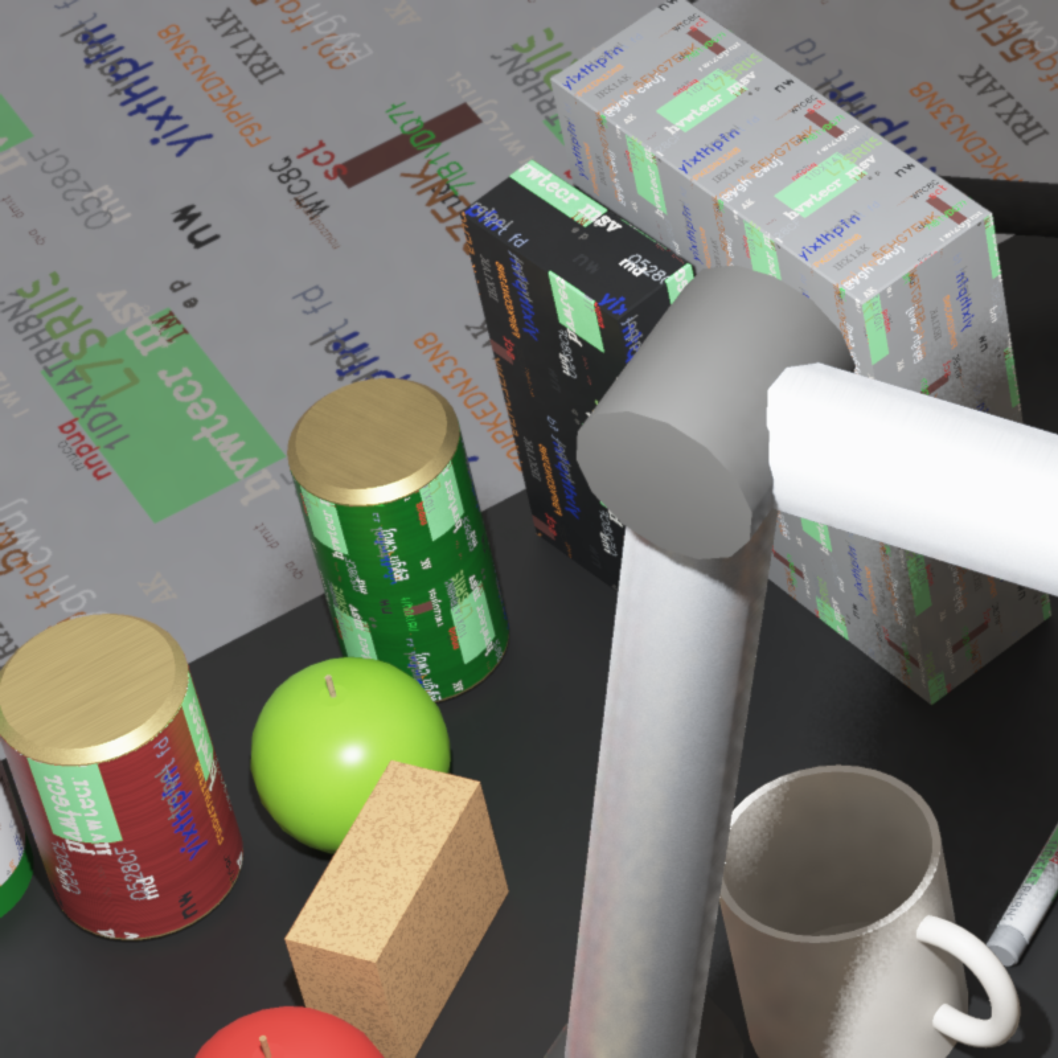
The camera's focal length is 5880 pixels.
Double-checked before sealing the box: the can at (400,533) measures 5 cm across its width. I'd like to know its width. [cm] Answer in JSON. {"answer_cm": 5}
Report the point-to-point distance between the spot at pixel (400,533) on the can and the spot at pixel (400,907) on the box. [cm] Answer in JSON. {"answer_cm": 12}
